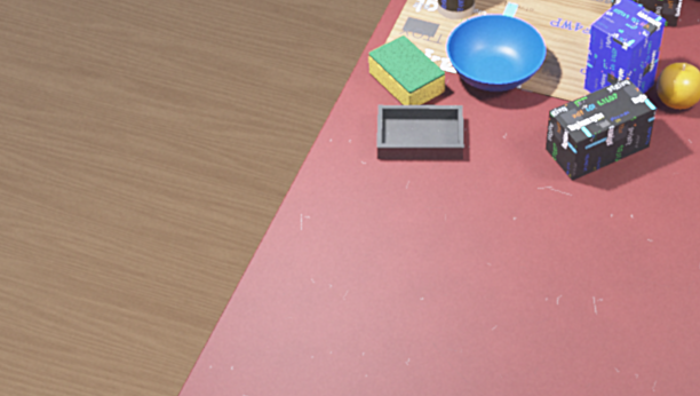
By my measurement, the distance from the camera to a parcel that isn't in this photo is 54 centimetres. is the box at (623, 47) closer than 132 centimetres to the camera No
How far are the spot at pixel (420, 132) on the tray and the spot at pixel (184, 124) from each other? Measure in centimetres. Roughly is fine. About 140 centimetres
